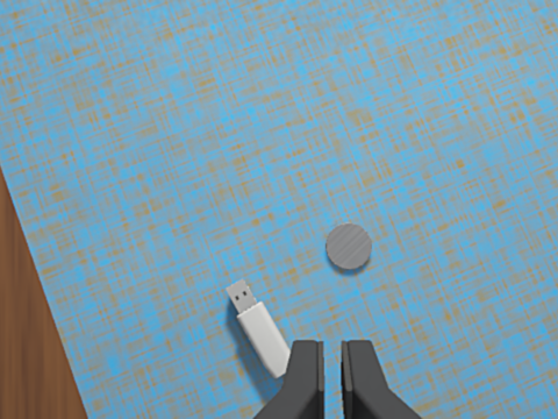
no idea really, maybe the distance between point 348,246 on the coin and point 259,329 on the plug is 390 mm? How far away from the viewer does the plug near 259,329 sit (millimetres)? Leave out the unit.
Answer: 205
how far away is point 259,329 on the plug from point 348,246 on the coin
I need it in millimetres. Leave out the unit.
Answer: 52
